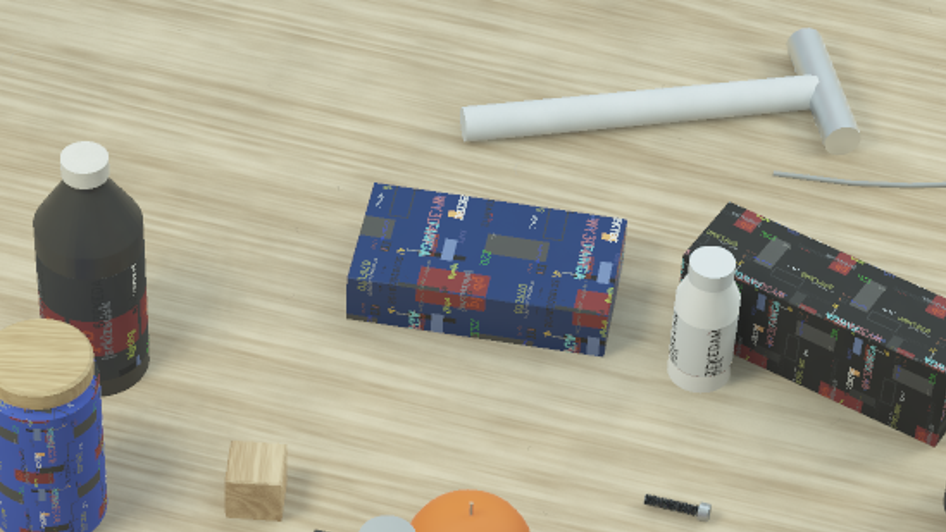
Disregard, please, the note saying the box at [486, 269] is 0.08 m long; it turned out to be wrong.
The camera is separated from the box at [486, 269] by 2.19 m.
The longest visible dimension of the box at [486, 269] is 0.18 m.
